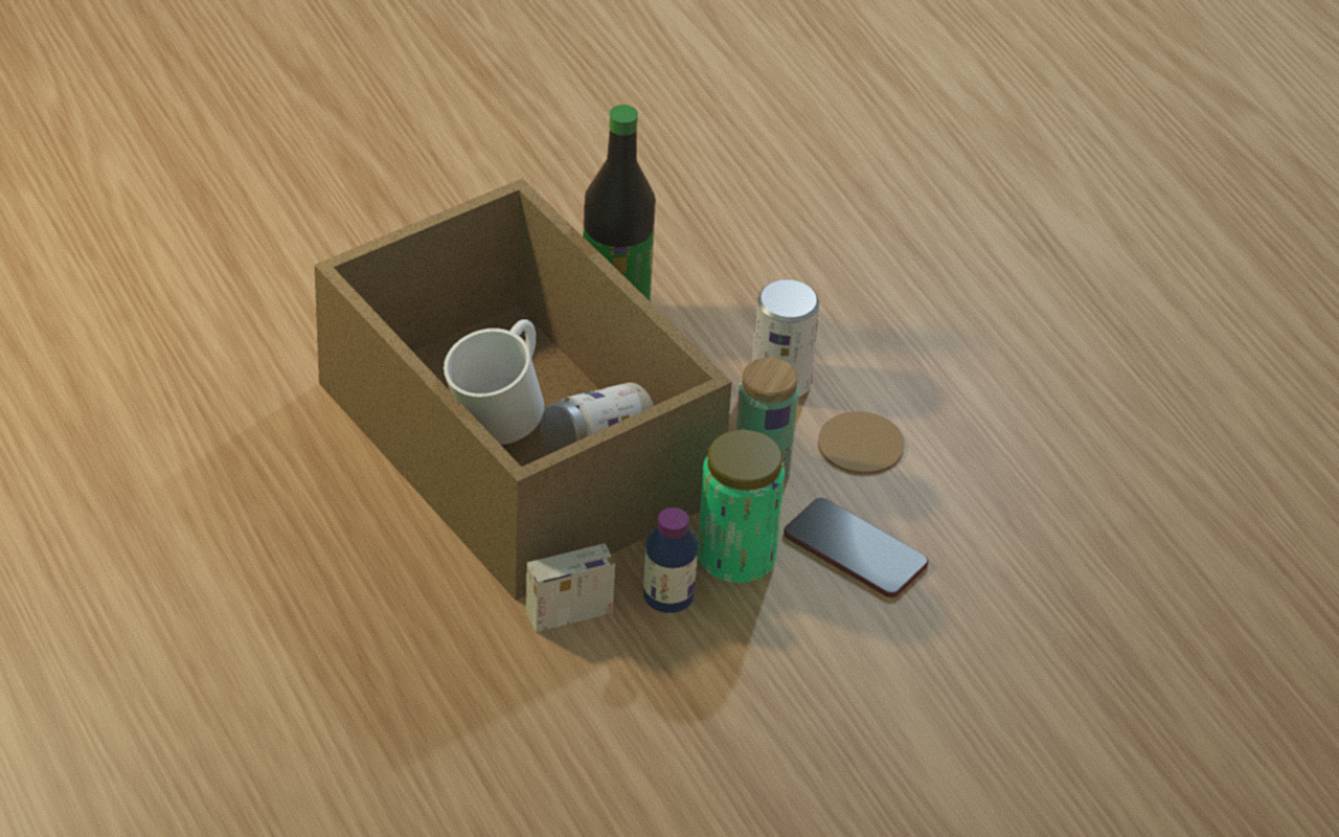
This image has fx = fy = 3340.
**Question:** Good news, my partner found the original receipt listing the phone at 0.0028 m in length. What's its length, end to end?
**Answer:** 0.0028 m can't be right. It looks like about 0.14 m.

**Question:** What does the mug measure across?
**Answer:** about 0.08 m

